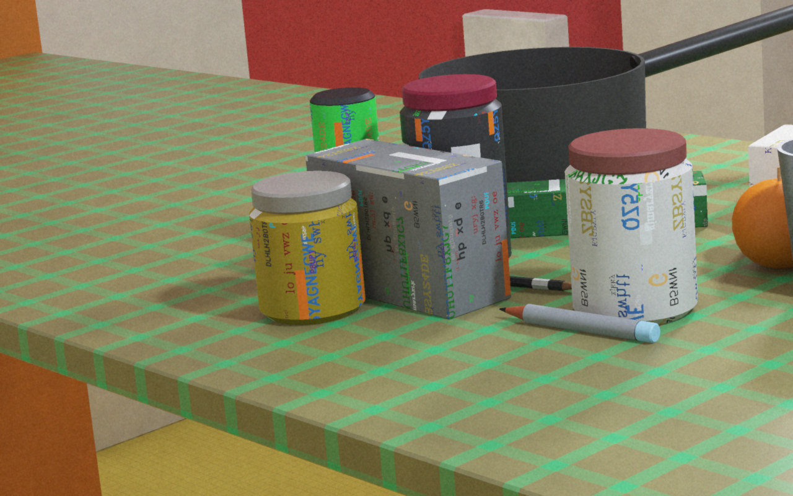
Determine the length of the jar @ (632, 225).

about 0.14 metres

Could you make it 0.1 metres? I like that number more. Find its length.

about 0.14 metres

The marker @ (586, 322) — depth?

about 1.28 metres

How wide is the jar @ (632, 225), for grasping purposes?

about 0.09 metres

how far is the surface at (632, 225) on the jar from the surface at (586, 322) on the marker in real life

about 0.07 metres

